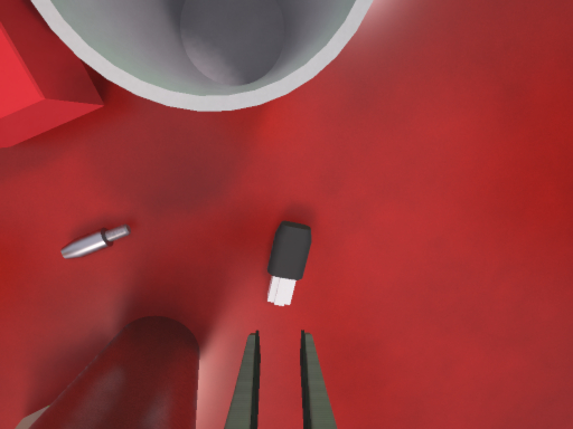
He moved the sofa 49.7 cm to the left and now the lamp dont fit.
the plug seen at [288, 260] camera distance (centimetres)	16.9
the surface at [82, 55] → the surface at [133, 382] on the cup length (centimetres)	11.3
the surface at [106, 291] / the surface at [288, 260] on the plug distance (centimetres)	9.4
